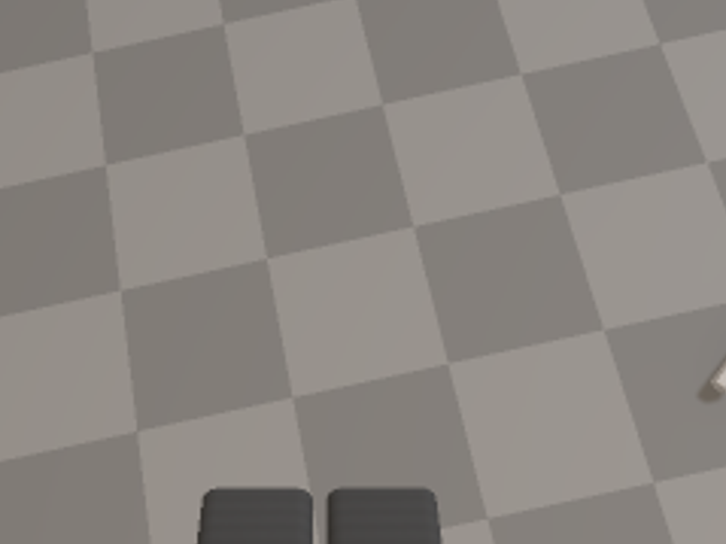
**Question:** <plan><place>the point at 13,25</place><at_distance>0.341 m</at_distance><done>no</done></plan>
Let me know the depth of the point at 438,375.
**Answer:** The point at 438,375 sits 0.234 m from the camera.

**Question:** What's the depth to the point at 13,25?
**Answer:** Relative to the camera, the point at 13,25 sits at a depth of 0.278 m.

